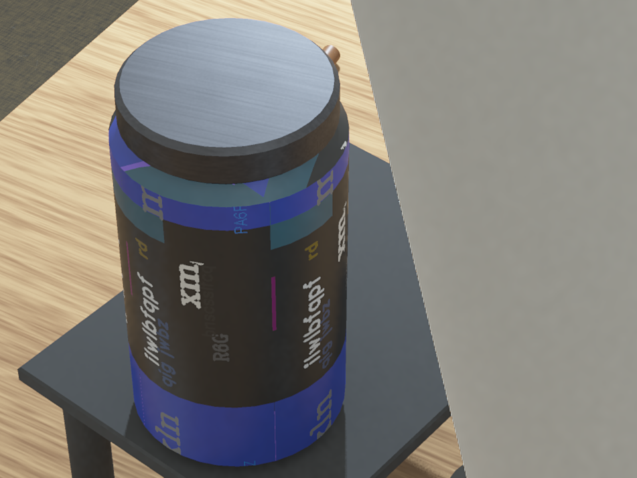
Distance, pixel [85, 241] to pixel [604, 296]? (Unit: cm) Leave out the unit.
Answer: 52.2
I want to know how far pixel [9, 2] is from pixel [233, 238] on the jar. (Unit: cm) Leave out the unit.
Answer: 203
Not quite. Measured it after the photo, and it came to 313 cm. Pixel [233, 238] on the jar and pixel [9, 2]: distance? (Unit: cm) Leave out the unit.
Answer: 313
